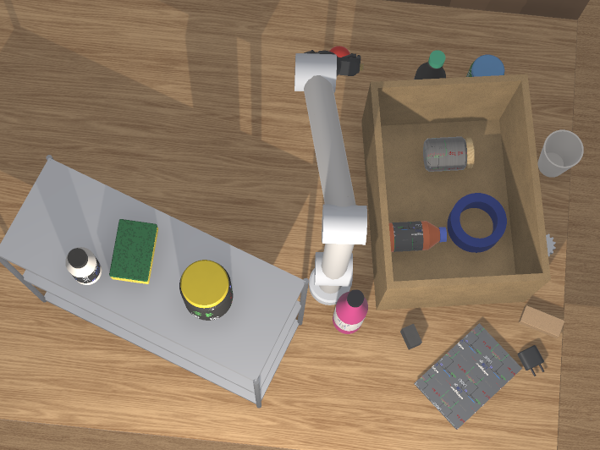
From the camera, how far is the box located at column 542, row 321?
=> 2.24 metres
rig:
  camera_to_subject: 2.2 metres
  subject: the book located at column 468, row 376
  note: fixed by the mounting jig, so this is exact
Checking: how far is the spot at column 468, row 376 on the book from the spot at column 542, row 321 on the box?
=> 0.18 metres
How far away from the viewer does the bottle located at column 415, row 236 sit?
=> 2.22 metres
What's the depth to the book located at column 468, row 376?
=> 2.2 metres
